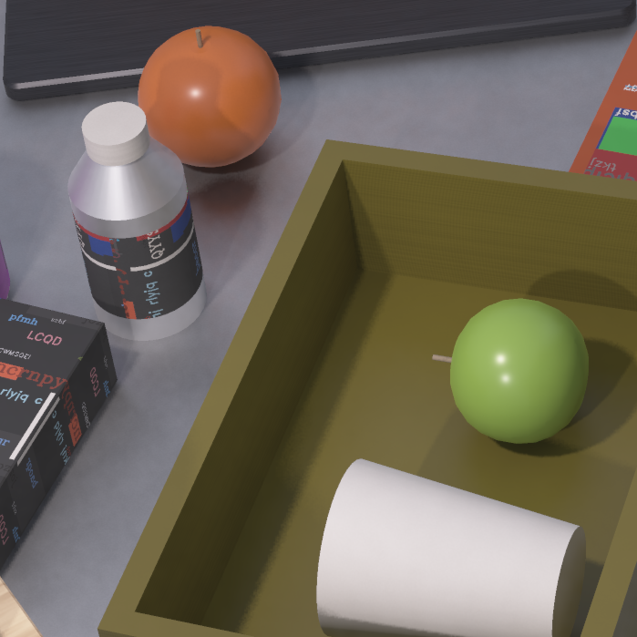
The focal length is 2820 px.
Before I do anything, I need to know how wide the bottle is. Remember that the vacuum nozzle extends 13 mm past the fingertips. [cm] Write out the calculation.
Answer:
Distance from the camera ≈ 132.3 cm
Edges: (78, 232), (190, 209)
Size in pixels = √((190 - 78)² + (232 - 209)²) = 114 px
Physical size = distance from the camera · size in pixels / focal length = 132.3 · 114 / 2820 = 5.3 cm
